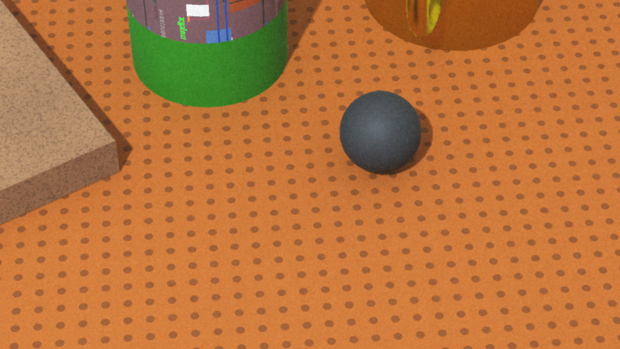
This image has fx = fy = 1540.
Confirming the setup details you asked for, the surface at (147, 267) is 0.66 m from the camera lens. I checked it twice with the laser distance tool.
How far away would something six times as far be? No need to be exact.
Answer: 3.96 m
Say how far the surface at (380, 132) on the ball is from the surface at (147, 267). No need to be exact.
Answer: 0.12 m
